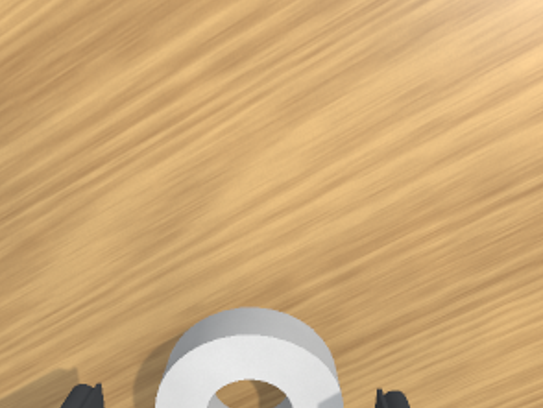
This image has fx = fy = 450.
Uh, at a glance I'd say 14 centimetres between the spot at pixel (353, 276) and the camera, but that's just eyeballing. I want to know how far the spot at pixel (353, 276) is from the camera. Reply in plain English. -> The spot at pixel (353, 276) sits about 16 centimetres away.
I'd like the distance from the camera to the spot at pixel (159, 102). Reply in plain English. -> Maybe 15 centimetres.
